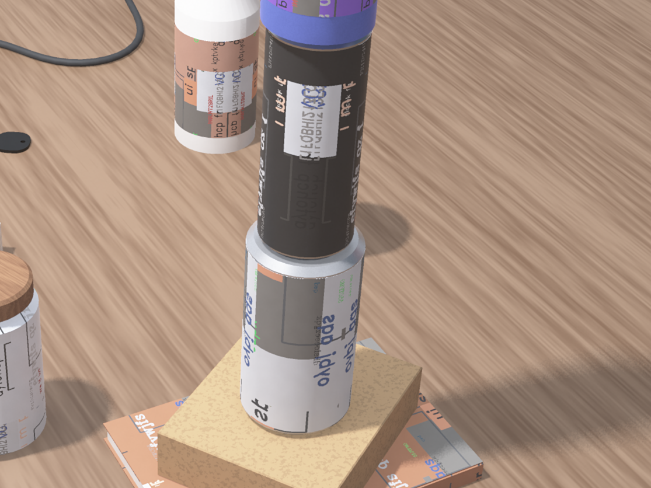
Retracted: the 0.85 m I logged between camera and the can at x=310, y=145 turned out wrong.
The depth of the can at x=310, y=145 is 0.74 m.
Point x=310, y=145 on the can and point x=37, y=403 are 0.27 m apart.
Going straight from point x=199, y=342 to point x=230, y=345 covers 0.02 m.
